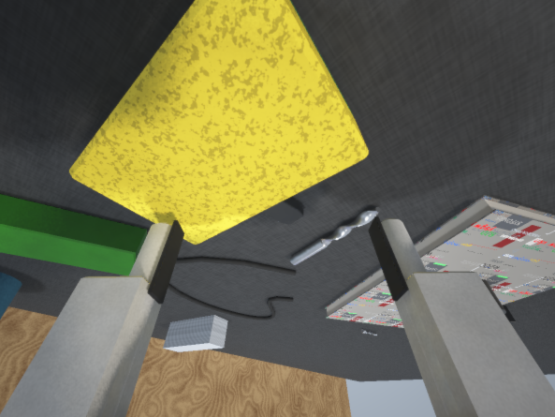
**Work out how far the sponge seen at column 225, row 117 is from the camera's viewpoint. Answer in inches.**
about 2.8in

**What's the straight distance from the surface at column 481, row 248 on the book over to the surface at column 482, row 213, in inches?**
about 1.5in

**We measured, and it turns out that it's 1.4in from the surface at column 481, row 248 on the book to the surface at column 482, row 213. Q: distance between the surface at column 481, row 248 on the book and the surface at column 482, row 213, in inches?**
1.4in

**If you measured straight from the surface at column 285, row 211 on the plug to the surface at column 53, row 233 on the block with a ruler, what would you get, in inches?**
about 5.5in

